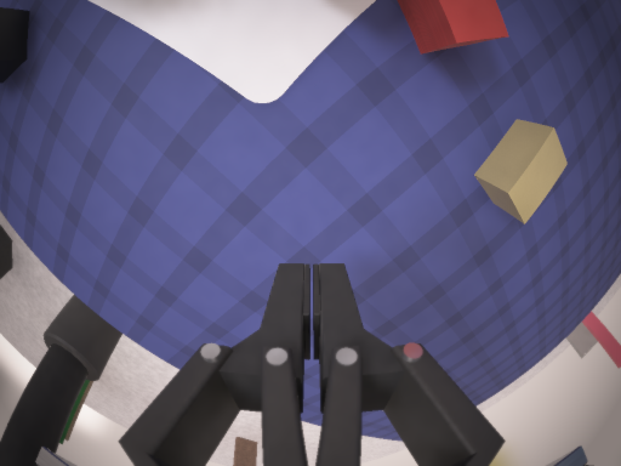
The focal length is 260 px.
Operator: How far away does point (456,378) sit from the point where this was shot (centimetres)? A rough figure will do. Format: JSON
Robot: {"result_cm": 25}
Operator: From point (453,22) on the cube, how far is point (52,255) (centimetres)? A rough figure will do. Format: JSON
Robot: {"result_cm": 31}
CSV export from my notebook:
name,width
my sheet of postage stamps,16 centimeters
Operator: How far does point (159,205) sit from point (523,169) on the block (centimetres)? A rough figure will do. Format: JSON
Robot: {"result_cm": 20}
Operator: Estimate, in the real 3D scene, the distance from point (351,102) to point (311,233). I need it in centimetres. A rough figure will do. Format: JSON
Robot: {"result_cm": 7}
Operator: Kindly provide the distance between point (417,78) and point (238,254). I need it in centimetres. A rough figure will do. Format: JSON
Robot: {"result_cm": 14}
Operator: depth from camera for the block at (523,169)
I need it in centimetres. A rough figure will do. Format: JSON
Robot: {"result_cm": 10}
